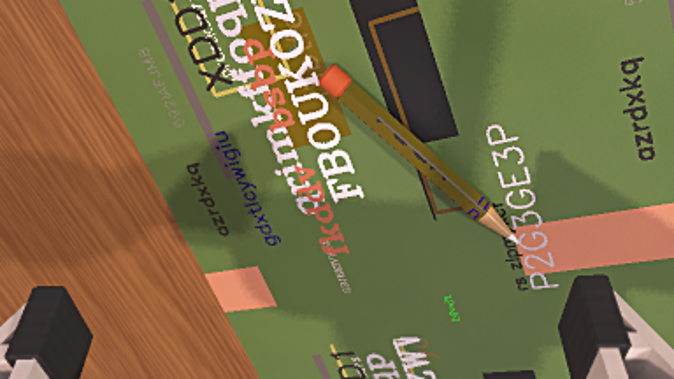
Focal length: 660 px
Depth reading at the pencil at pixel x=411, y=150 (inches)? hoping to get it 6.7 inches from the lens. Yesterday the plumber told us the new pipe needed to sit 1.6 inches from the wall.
About 8.4 inches

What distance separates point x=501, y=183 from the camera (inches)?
About 8.6 inches

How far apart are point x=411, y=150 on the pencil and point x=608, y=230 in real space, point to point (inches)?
About 2.8 inches

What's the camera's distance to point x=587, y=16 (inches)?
About 7.3 inches

